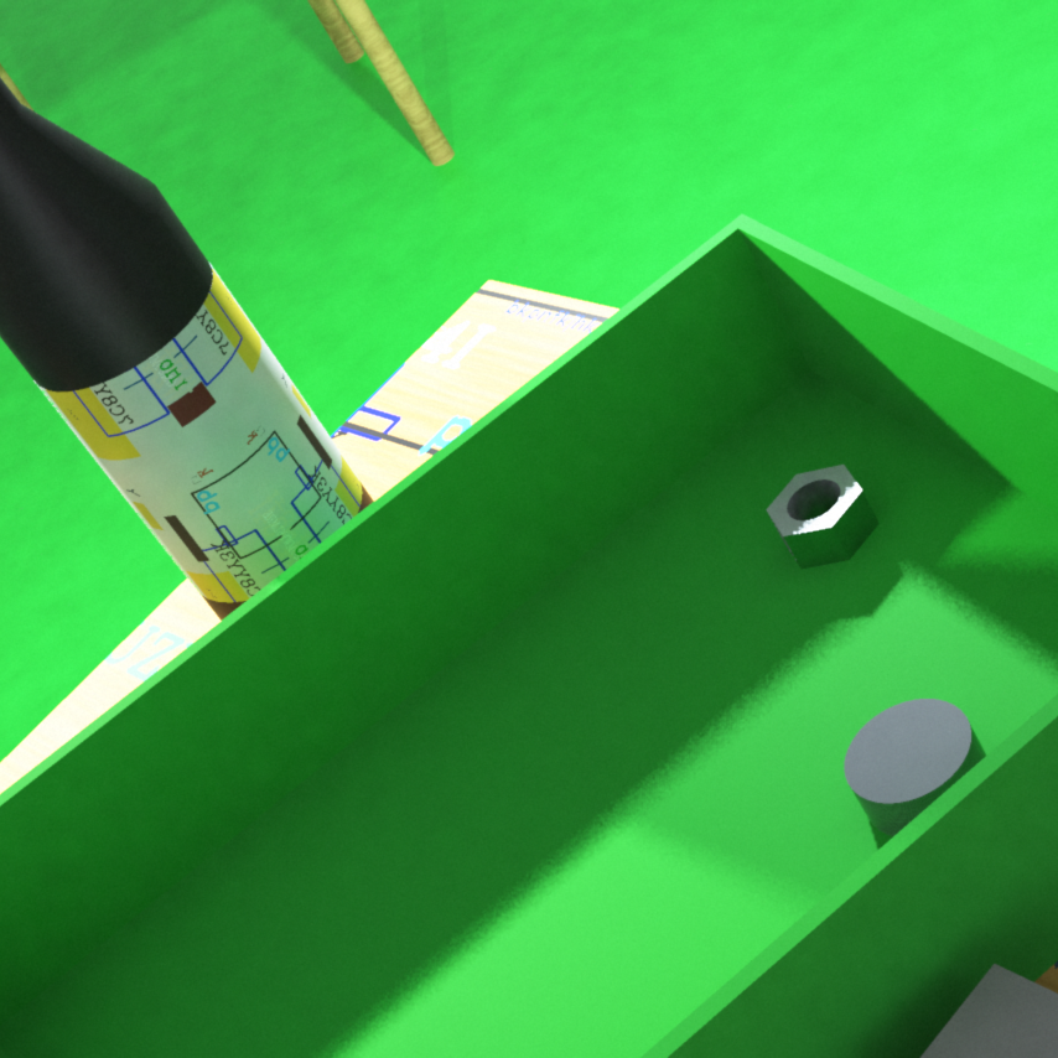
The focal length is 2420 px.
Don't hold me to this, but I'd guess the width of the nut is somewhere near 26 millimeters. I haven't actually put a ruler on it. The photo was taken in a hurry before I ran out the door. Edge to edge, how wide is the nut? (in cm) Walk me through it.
Depth ≈ 84.3 cm
Edges: (783, 539), (862, 494)
Apparent span = √((862 - 783)² + (539 - 494)²) = 91 px
True span = depth · apparent span / focal length = 84.3 · 91 / 2420 = 3.2 cm
